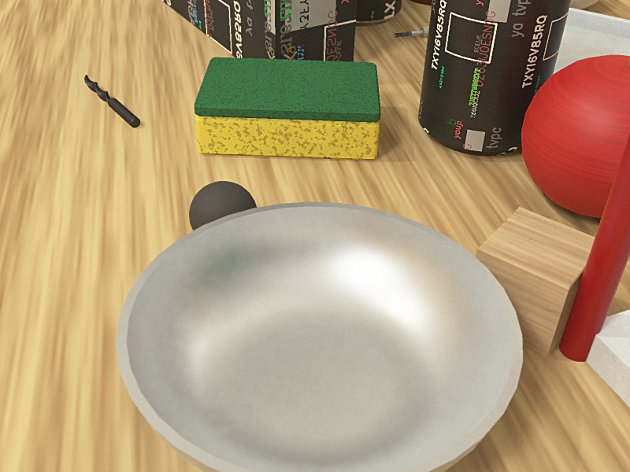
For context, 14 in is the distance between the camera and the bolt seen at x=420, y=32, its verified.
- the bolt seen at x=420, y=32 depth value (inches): 14
